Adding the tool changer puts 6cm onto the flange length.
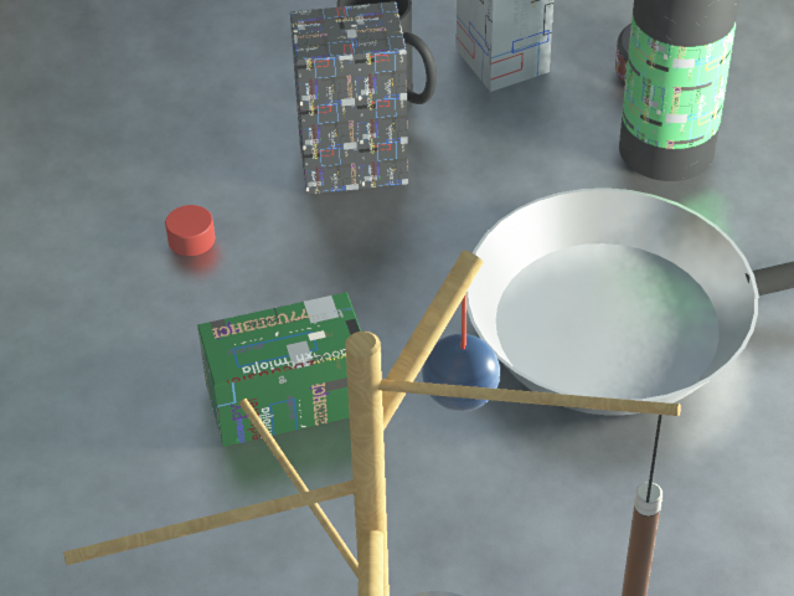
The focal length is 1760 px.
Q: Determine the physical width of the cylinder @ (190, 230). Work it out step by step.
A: Distance ≈ 152.8 cm
Opposite edges: (166, 230), (214, 230)
Apparent size = 214 - 166 = 48 px
True size = distance * apparent size / focal length = 152.8 * 48 / 1760 = 4.2 cm
